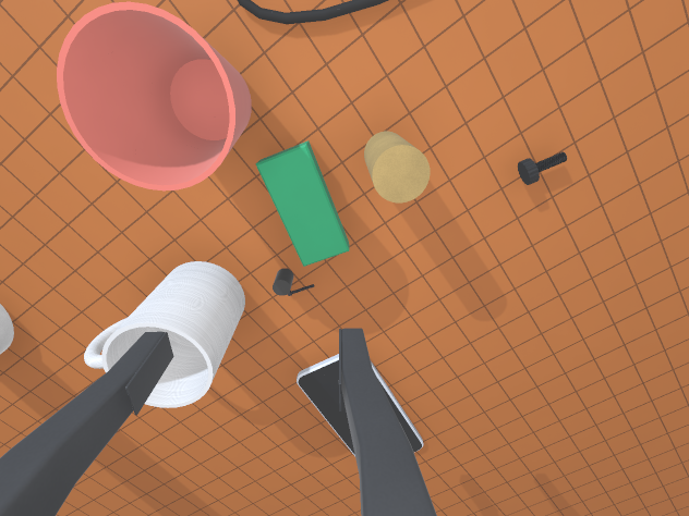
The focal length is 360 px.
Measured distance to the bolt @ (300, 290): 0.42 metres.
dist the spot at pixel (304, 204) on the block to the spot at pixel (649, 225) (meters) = 0.37
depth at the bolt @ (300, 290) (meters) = 0.42
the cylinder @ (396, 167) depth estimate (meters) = 0.27
